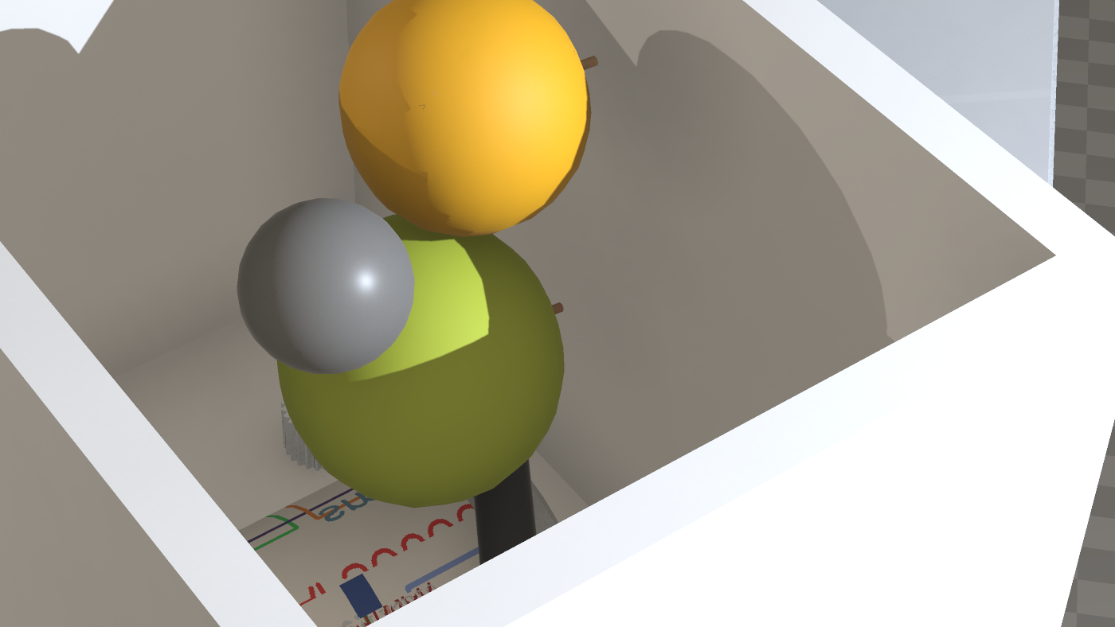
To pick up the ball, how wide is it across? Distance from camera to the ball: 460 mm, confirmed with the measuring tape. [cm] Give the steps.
Distance from the camera = 46.0 cm (given)
Edge pixels: (237, 286), (413, 286)
Apparent span = 413 − 237 = 176 px
Focal length ≈ 2560 px
Actual span = distance from the camera × apparent span ÷ focal length = 46.0 × 176 ÷ 2560 = 3.2 cm
